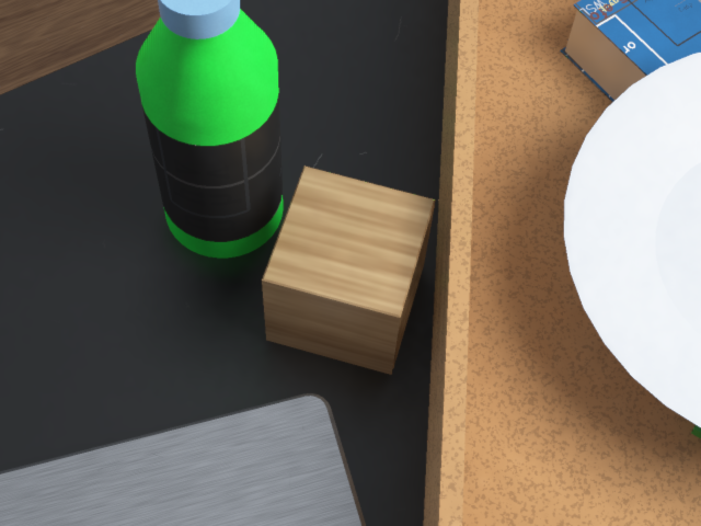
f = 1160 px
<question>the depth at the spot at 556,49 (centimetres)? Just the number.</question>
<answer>60.5</answer>
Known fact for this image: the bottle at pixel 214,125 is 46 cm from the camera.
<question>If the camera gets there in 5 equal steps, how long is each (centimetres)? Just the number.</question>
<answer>9.2</answer>
